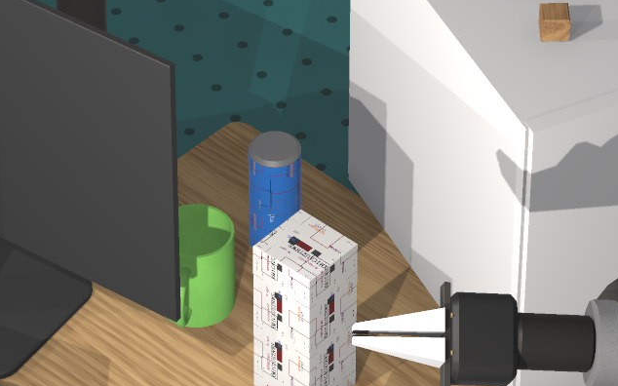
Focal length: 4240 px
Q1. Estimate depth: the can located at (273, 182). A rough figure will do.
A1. 4.2 m

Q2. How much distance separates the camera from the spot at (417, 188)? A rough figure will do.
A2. 4.2 m

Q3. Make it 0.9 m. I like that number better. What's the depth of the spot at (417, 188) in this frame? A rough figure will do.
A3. 4.2 m

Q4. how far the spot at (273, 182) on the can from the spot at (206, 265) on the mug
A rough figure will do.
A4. 0.1 m

